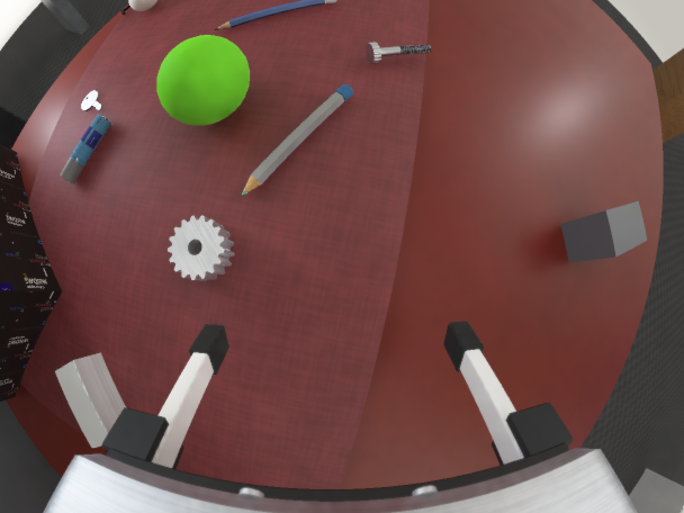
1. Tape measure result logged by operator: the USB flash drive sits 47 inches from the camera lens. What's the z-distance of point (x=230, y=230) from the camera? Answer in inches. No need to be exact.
7
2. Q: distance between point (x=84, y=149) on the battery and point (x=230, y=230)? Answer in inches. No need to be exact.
7
